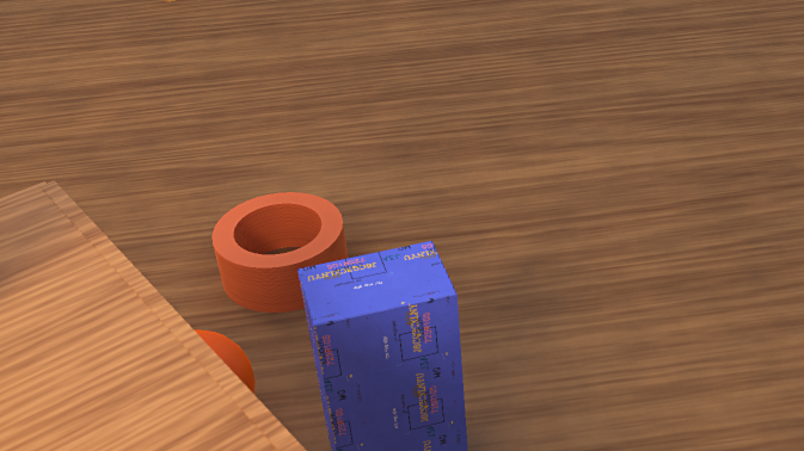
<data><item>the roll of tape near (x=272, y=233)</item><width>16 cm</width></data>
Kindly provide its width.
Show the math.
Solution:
Actual size ≈ 16.0 cm, as given
So the width is 16.0 cm.
